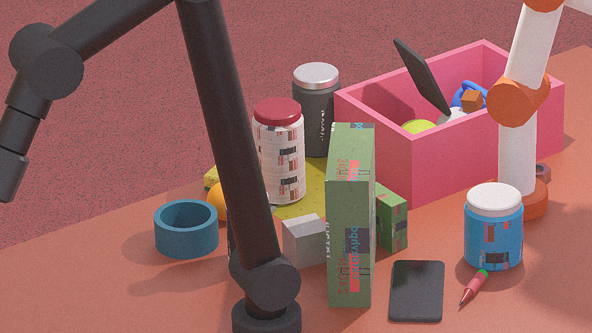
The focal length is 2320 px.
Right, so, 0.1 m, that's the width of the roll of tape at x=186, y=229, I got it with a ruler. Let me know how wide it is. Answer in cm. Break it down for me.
Real size ≈ 10.0 cm (as stated)
So the width is 10.0 cm.
